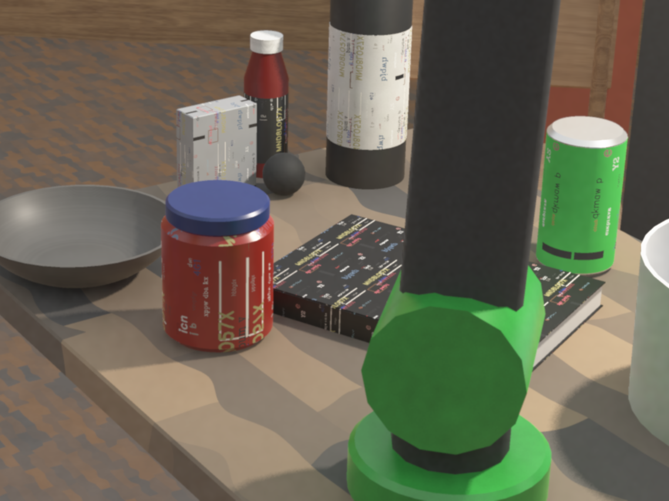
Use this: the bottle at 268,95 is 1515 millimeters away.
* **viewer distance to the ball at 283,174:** 1487 millimeters
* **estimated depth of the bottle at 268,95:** 1515 millimeters
